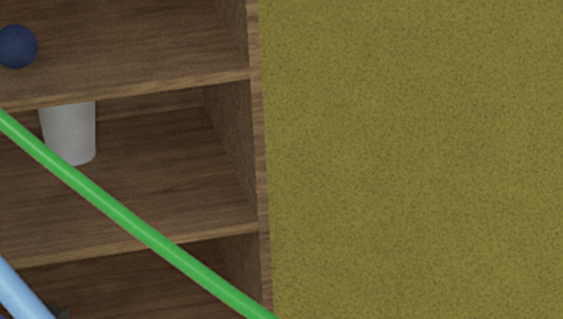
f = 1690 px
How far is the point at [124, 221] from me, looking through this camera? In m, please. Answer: about 0.309 m
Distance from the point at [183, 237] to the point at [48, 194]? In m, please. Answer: about 0.157 m
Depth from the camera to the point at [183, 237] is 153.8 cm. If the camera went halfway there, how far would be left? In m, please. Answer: 0.769 m
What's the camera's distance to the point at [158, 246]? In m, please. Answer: about 0.306 m
